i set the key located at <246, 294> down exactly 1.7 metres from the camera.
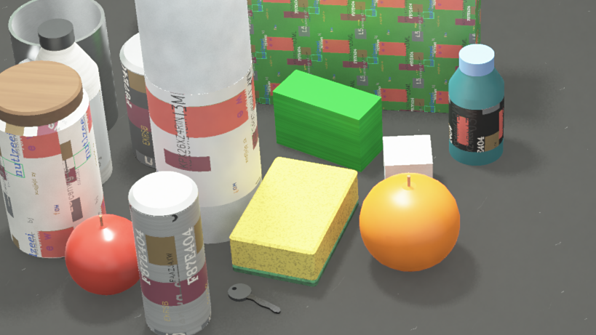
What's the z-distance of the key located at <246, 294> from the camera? 1.7 metres.
